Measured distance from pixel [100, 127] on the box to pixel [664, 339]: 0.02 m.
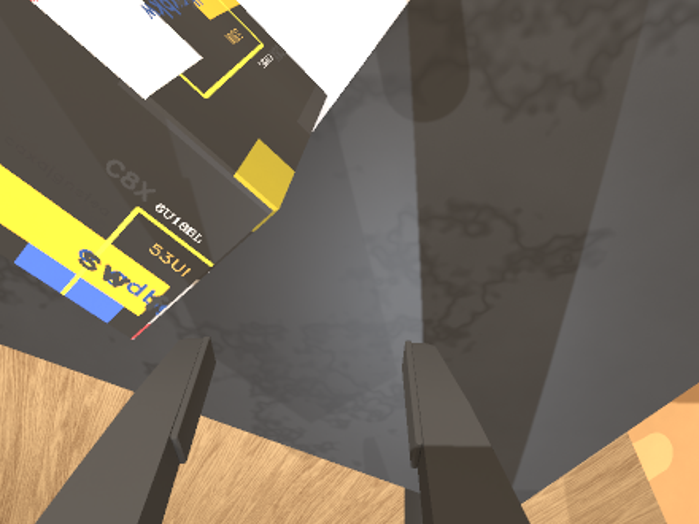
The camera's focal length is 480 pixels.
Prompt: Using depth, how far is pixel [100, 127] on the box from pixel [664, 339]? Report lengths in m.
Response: About 0.269 m, going by the photo. Is 0.02 m a typo?

